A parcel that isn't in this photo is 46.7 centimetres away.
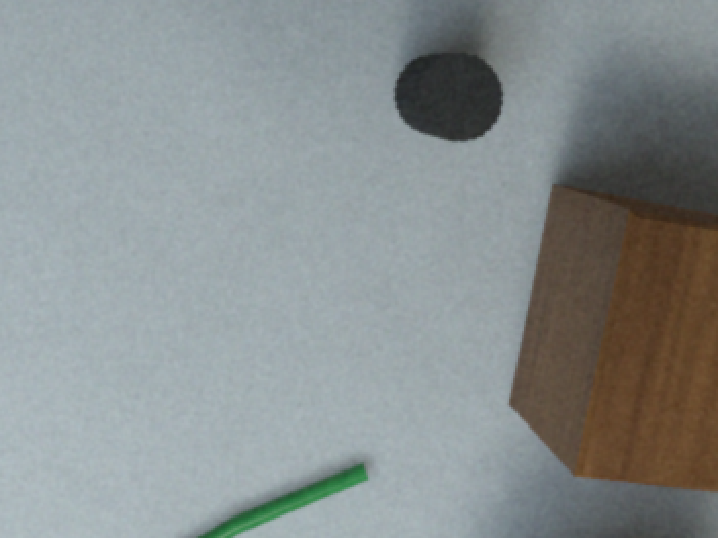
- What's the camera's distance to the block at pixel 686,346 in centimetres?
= 21
